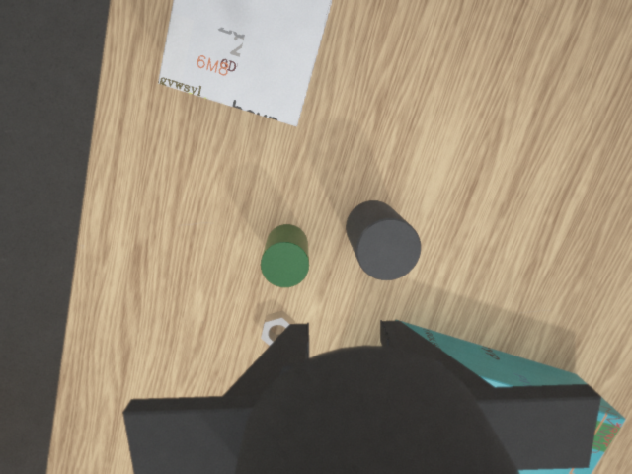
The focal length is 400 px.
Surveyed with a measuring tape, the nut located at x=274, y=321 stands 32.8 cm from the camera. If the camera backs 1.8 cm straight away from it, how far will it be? 34.6 cm
